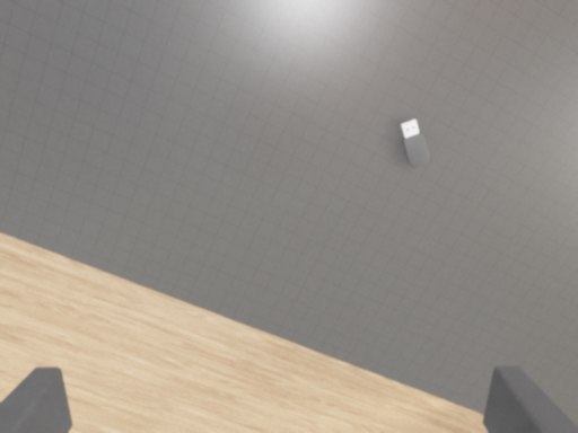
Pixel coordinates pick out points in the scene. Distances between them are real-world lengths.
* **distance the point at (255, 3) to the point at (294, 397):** 1.232 m.
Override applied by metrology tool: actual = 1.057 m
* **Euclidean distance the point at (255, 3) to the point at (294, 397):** 1.057 m.
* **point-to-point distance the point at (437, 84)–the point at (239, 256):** 0.192 m.
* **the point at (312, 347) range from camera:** 0.35 m.
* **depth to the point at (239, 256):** 0.319 m.
